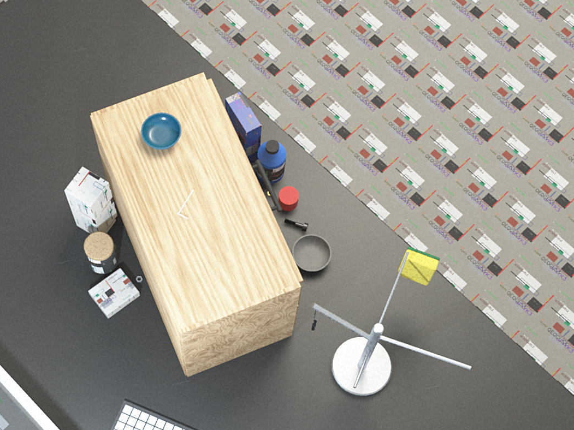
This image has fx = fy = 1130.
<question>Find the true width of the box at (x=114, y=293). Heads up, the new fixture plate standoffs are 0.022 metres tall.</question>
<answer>0.09 metres.</answer>
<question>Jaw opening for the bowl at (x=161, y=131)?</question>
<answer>0.08 metres.</answer>
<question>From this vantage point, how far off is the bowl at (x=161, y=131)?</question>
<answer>2.23 metres.</answer>
